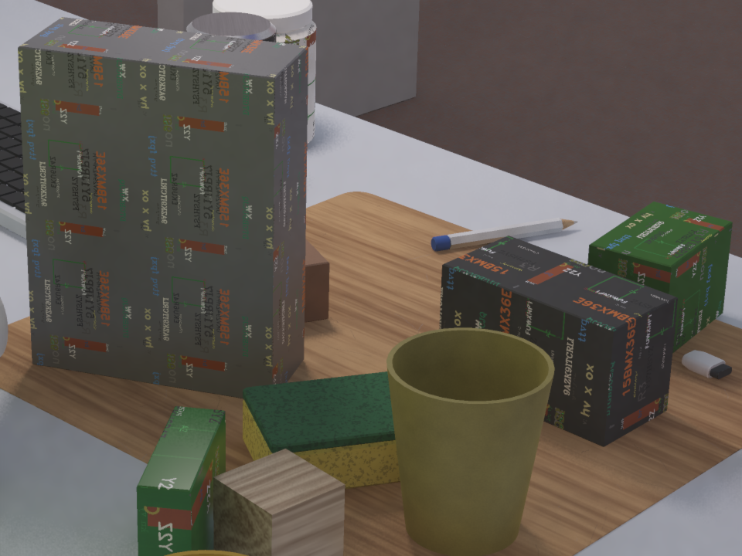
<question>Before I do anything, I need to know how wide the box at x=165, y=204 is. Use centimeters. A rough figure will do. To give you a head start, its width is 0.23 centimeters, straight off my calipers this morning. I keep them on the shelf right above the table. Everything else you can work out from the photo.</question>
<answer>I think there's been a mix-up: it looks like 17 centimeters, not 0.23 centimeters.</answer>
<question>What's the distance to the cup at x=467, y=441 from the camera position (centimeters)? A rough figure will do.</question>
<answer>approximately 107 centimeters</answer>
